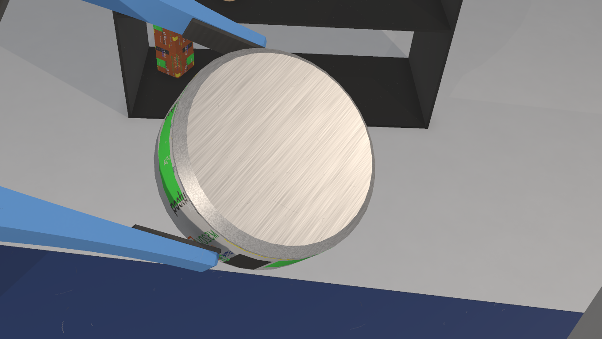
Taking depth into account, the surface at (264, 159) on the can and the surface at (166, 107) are 138.8 centimeters apart.
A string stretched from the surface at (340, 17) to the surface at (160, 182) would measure 122.5 centimeters.
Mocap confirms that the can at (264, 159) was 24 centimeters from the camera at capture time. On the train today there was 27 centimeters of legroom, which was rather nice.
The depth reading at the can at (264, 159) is 24 centimeters.
